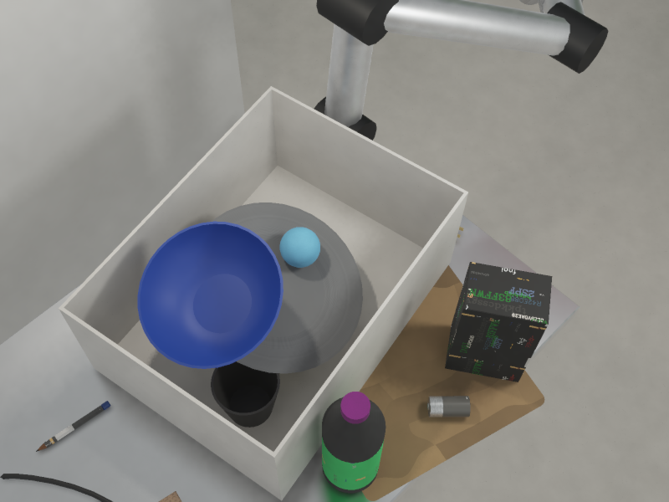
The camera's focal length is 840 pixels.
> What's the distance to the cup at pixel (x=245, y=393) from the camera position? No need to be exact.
107 centimetres
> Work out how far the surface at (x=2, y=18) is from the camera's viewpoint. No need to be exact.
106 centimetres
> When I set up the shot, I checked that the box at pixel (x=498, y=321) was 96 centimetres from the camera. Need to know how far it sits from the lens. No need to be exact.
96 centimetres
